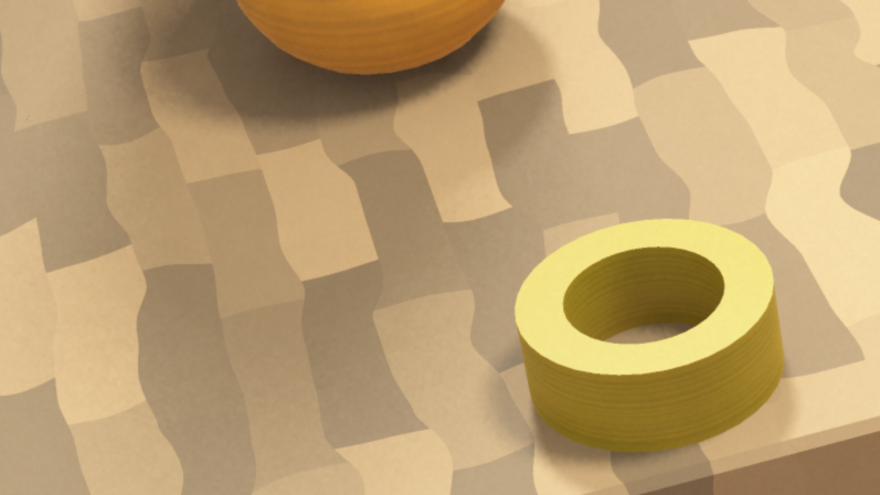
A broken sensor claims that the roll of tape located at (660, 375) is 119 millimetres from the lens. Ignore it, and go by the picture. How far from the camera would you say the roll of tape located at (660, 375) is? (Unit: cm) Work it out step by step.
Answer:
Physical span ~ 5.0 cm
Edge pixels: (522, 355), (777, 316)
Apparent span = sqrt((777 - 522)**2 + (355 - 316)**2) = 258 px
Focal length ~ 3480 px
Distance = focal length * physical span / apparent span = 3480 * 5.0 / 258 = 67.4 cm
